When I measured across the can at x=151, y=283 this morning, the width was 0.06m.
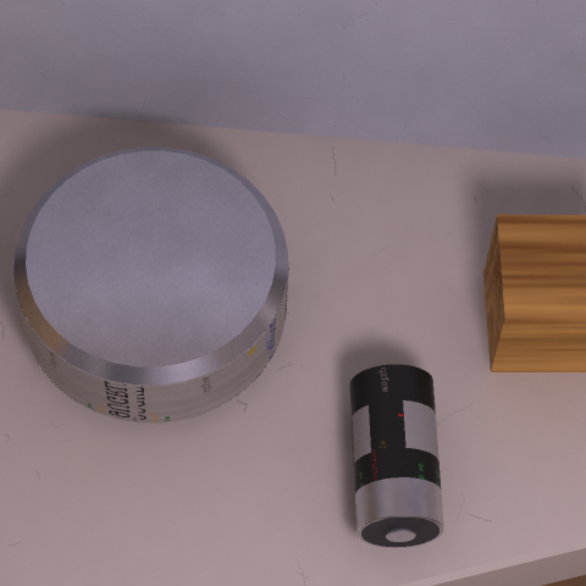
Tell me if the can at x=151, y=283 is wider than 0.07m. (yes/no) no
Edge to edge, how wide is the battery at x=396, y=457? 0.02m
